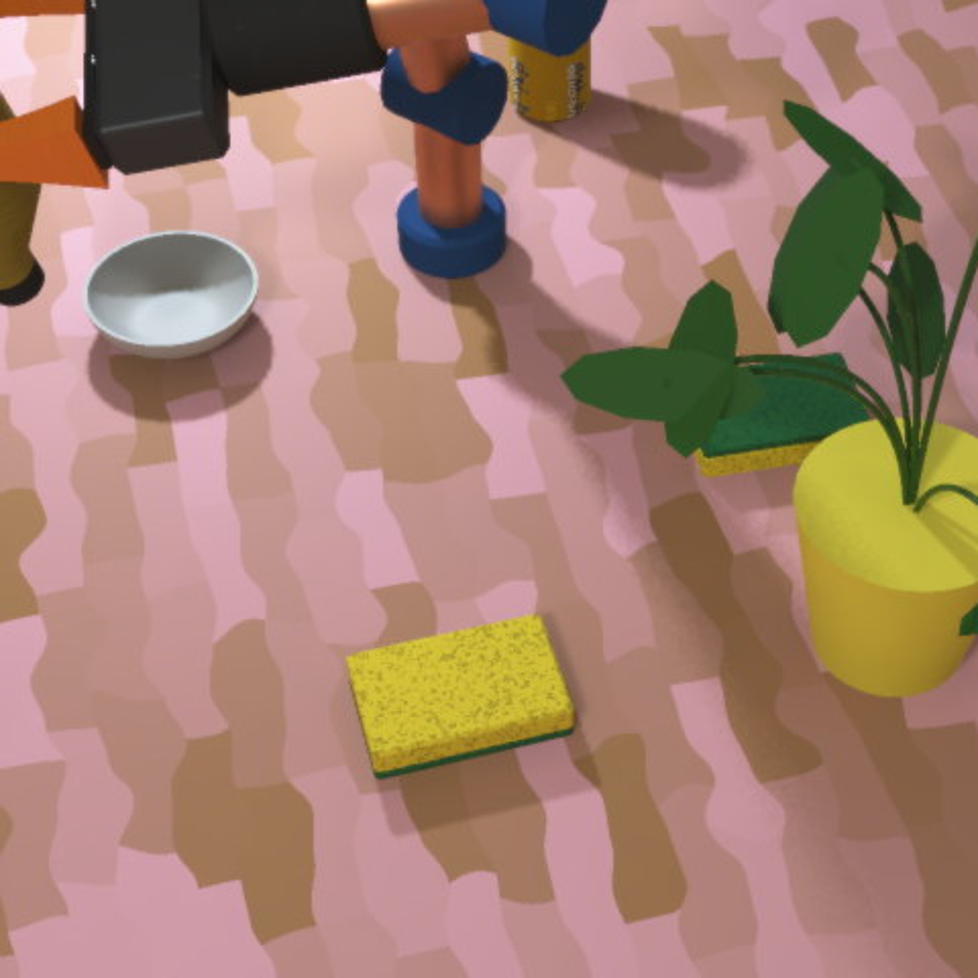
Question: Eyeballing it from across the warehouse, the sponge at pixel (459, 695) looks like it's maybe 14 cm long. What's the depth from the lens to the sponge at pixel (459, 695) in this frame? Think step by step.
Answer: Real size ≈ 11.4 cm
Edge pixels: (360, 718), (558, 672)
Size in the image = √((558 - 360)² + (718 - 672)²) = 203 px
Focal length ≈ 2100 px
Depth = focal length × real size / size in the image = 2100 × 11.4 / 203 = 117.9 cm
